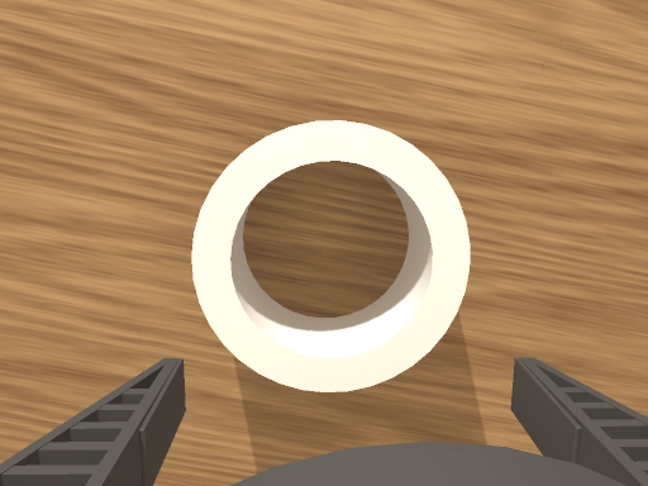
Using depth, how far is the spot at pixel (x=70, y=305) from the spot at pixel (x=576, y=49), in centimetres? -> 25.4 centimeters
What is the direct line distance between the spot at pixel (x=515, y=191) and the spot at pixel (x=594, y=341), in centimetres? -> 8.5 centimeters
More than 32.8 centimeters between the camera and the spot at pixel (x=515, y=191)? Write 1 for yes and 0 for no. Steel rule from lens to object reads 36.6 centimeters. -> 1
